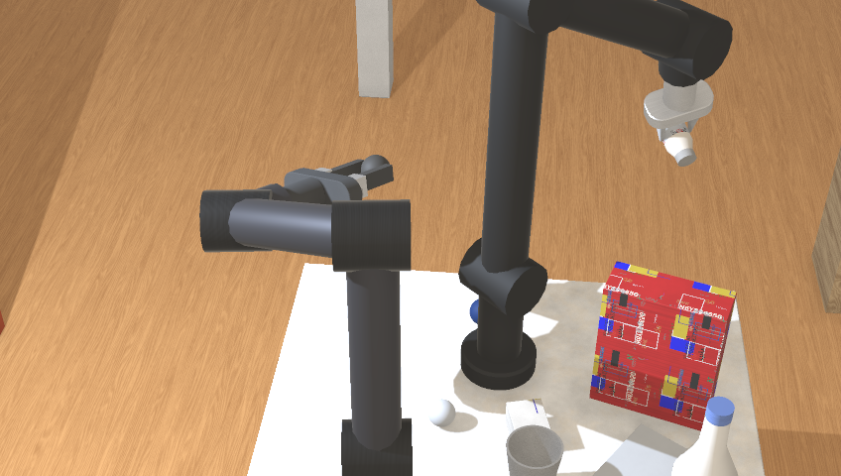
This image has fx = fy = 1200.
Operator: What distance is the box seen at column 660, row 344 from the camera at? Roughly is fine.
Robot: About 165 centimetres
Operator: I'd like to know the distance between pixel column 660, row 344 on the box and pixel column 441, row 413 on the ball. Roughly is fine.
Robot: About 32 centimetres
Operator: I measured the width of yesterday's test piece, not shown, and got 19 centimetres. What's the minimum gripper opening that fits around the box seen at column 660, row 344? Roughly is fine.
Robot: About 17 centimetres
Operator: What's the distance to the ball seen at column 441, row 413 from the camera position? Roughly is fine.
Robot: About 170 centimetres
